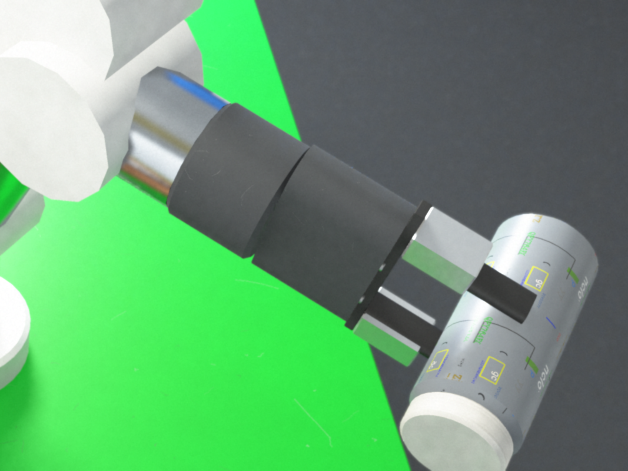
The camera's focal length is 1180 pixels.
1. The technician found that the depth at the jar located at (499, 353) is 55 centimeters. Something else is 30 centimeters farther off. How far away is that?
85 centimeters
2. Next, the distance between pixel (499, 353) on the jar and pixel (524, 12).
214.4 centimeters
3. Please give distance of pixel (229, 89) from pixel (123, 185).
17.7 centimeters
